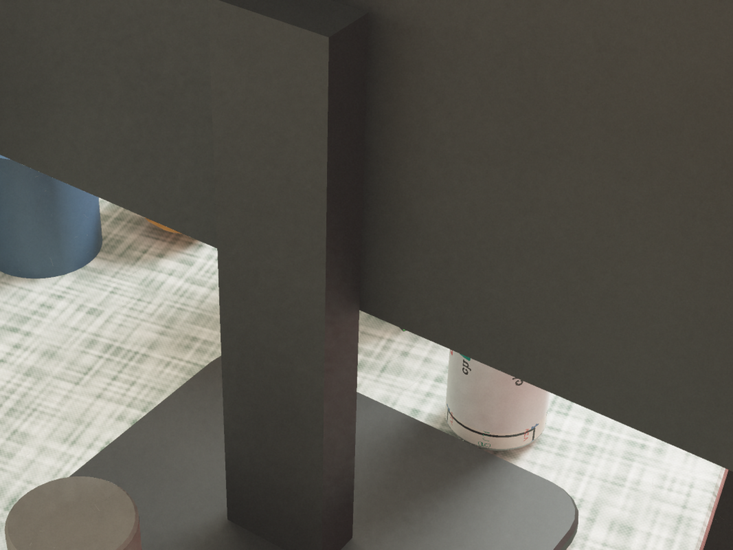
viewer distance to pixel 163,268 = 89.8 cm
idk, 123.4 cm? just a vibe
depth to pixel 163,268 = 89.8 cm
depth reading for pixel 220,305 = 64.3 cm
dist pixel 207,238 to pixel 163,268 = 23.6 cm
